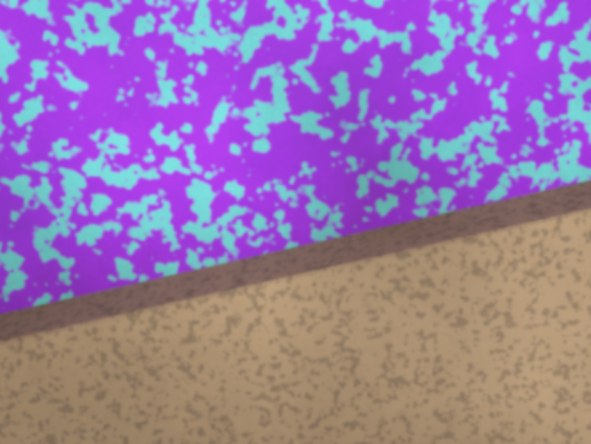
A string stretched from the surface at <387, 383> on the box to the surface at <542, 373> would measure 4.5cm.
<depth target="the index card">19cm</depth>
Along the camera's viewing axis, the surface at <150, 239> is 21.9cm out.
